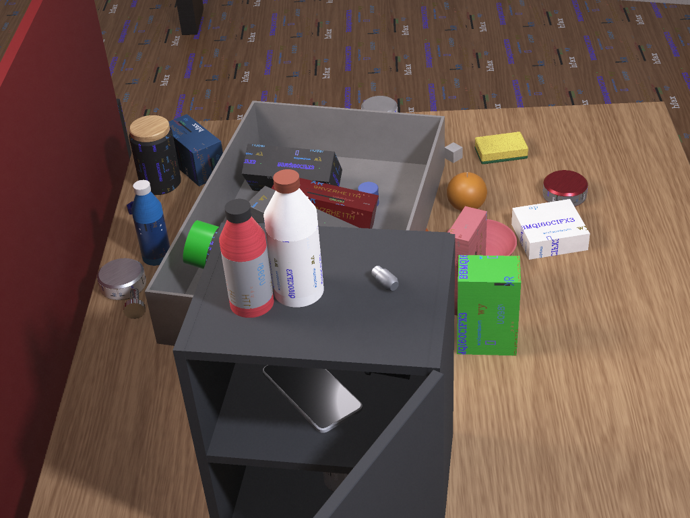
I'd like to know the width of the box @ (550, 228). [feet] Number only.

0.4

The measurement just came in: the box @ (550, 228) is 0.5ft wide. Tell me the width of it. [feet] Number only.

0.5

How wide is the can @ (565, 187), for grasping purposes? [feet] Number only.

0.3

